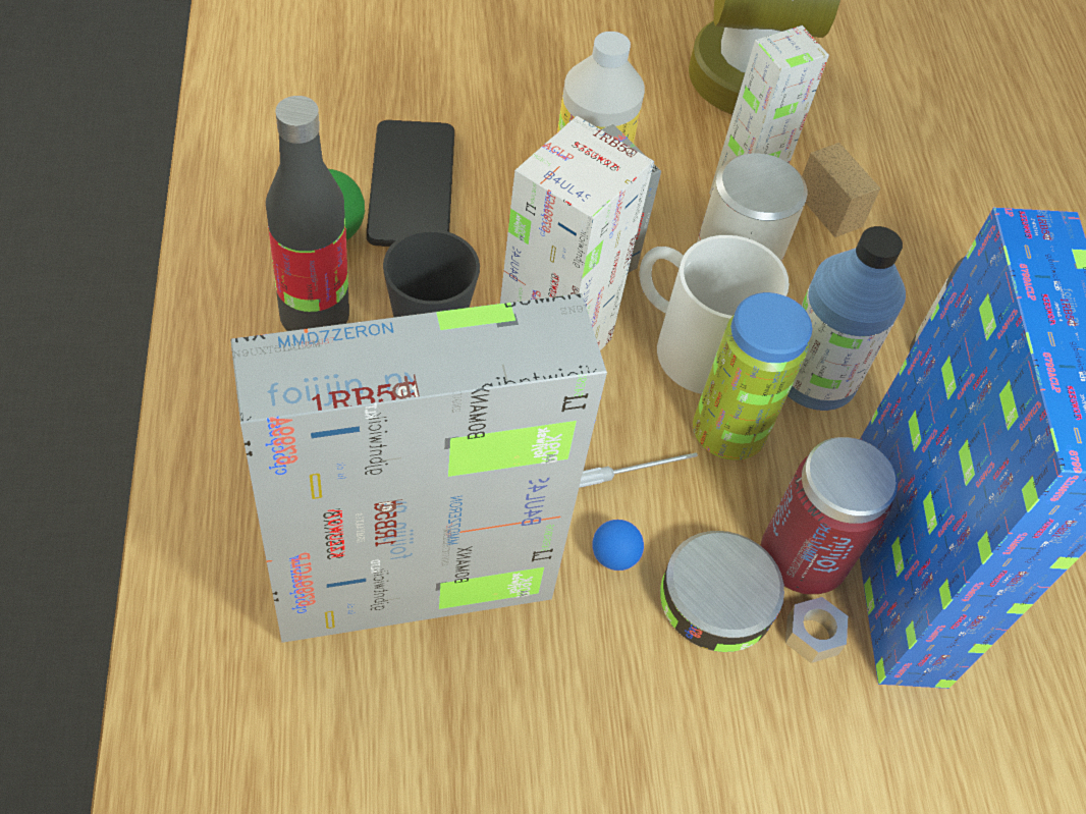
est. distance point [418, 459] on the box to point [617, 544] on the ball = 9.8in
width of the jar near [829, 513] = 2.6in
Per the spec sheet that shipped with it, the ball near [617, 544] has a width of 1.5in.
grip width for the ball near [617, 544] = 1.5in
